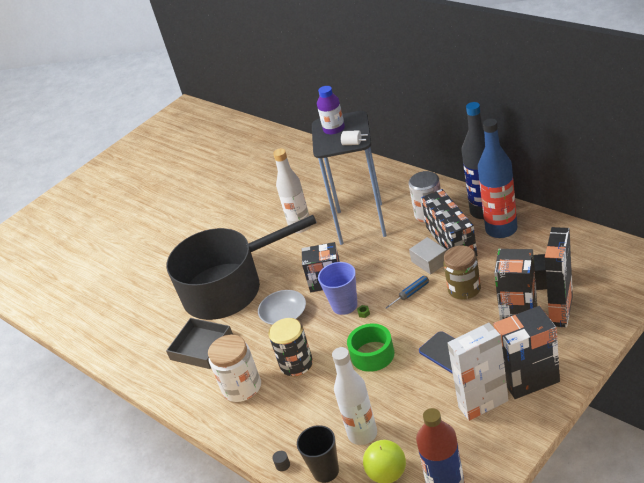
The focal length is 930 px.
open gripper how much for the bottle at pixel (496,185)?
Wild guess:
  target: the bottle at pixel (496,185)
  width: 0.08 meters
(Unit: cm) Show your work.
Distance: about 209.7 cm
Endpoints: (479, 180), (512, 176)
Size in the image = sqrt((512 - 479)^2 + (180 - 176)^2) = 33 px
True size = distance * size in the image / focal length = 209.7 * 33 / 930 = 7.4 cm
